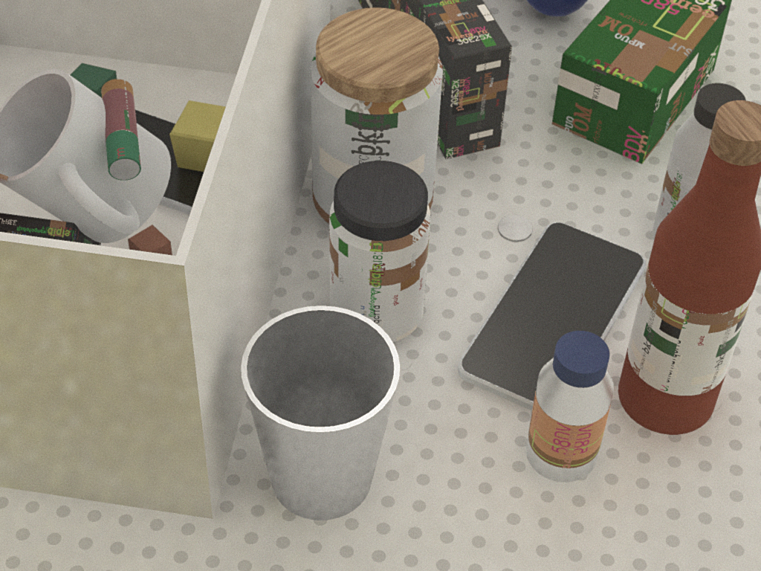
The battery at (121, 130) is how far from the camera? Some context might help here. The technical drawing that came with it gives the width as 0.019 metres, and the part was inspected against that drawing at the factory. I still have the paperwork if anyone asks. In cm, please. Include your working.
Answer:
Physical span = 1.9 cm, as given
Edge pixels: (106, 131), (136, 128)
Apparent span = √((136 - 106)² + (131 - 128)²) = 30 px
Focal length ≈ 1470 px
Distance = focal length · physical span / apparent span = 1470 · 1.9 / 30 = 93.1 cm
